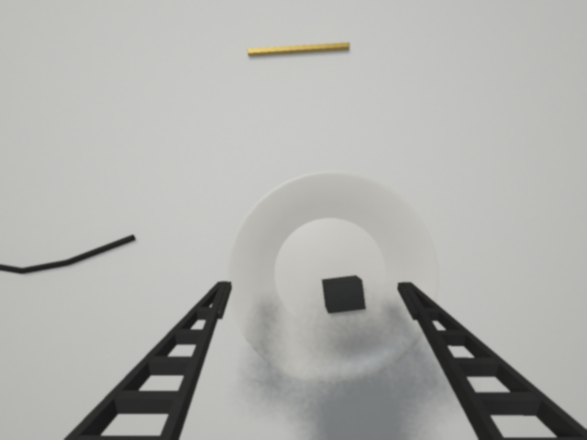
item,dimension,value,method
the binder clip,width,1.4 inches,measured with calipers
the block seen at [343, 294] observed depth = 8.8 inches
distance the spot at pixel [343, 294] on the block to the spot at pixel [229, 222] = 3.9 inches
